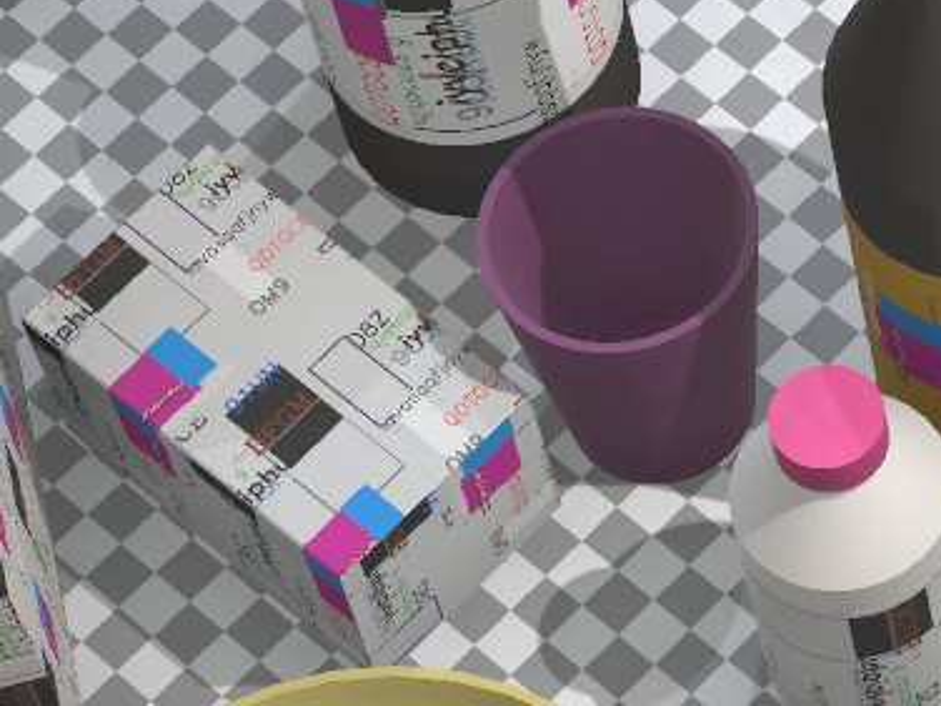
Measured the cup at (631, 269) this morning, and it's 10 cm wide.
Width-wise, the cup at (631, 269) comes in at 10 cm.
